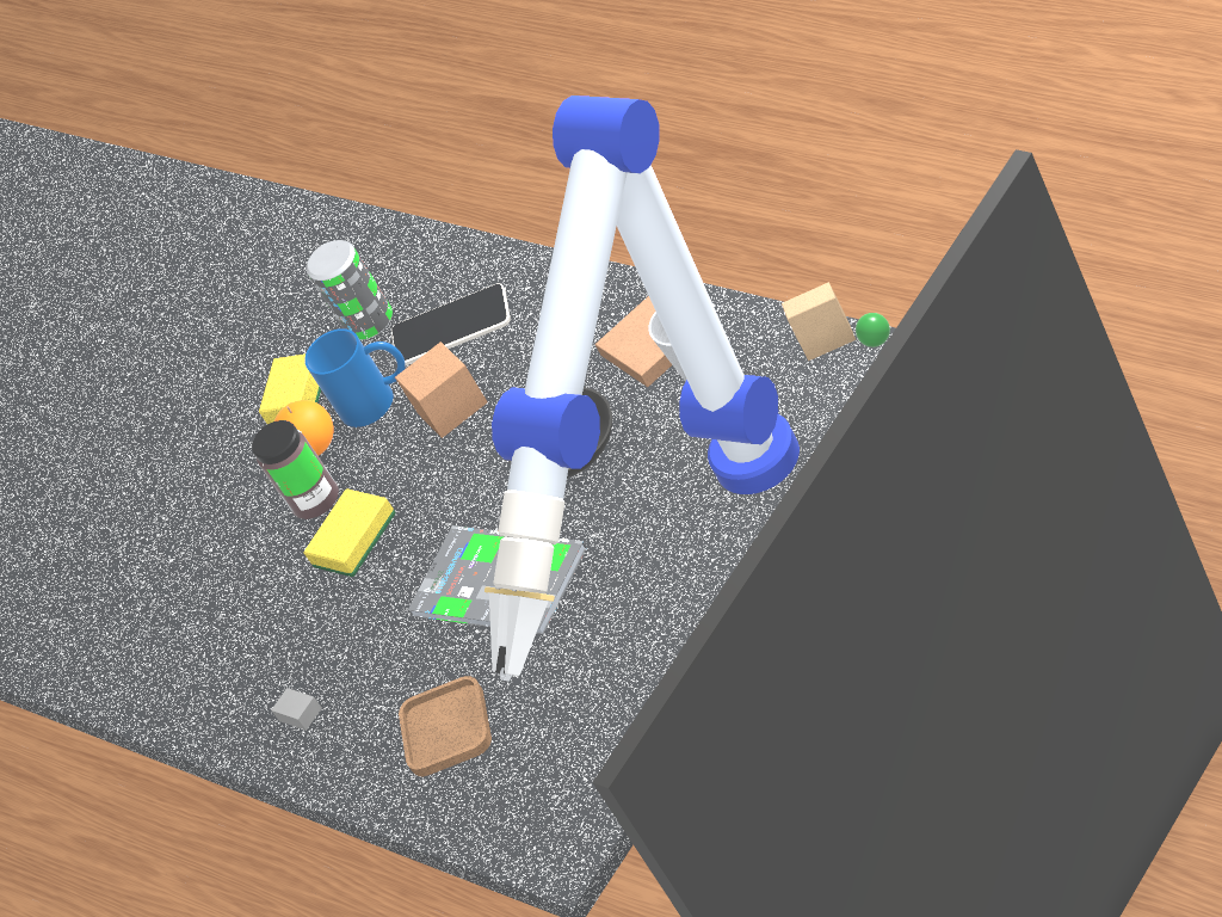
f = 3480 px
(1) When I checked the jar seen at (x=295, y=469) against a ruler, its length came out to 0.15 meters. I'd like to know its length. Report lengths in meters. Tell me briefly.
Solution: The span of the jar seen at (x=295, y=469) along its longest direction is 0.15 meters.
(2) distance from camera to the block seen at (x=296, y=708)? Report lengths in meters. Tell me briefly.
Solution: The block seen at (x=296, y=708) has a depth from the camera of 4.56 meters.
